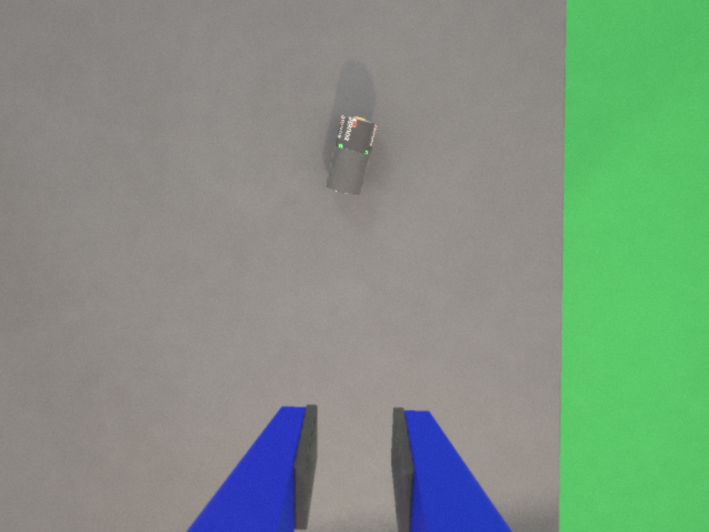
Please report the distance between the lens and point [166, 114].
12.7 in

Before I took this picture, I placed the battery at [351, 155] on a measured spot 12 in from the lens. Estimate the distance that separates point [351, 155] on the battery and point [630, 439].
55.2 in

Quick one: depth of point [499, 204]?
13.6 in

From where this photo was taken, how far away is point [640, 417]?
51 in

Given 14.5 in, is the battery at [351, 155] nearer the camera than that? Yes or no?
yes

